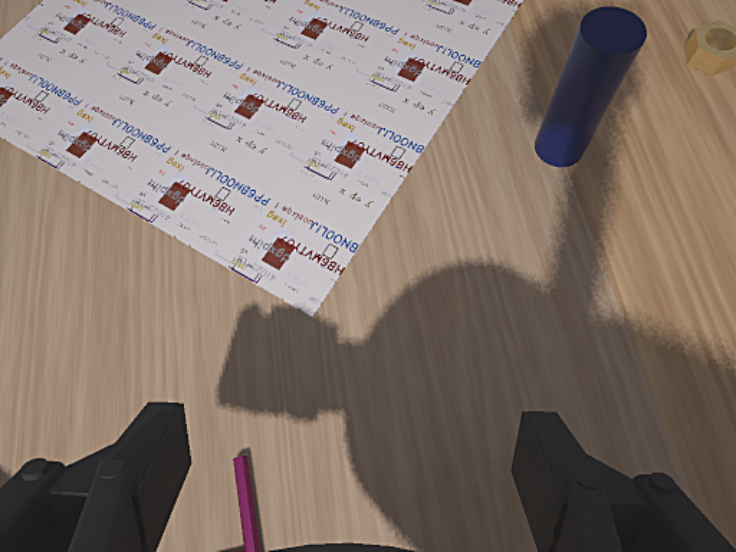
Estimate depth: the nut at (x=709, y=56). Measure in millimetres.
223 mm.

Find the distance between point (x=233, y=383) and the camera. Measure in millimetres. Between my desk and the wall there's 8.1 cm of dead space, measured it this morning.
187 mm.

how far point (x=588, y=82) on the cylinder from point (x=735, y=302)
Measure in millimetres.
96 mm.

